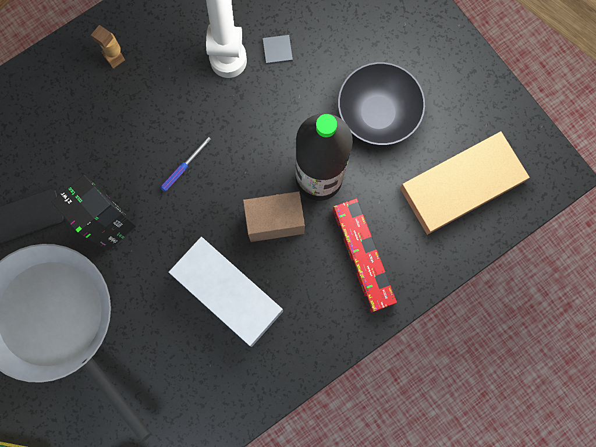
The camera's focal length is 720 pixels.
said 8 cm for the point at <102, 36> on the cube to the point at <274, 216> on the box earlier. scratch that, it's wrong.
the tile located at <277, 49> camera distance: 138 cm
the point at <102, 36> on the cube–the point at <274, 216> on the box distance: 45 cm
